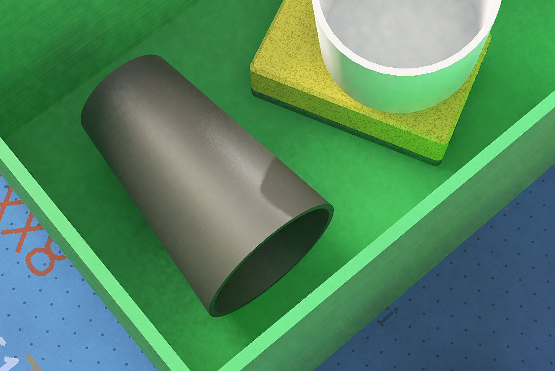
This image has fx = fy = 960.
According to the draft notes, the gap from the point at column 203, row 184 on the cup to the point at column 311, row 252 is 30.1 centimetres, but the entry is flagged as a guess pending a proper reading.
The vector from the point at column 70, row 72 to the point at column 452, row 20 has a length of 19.6 centimetres.
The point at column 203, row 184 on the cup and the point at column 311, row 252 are 8.5 centimetres apart.
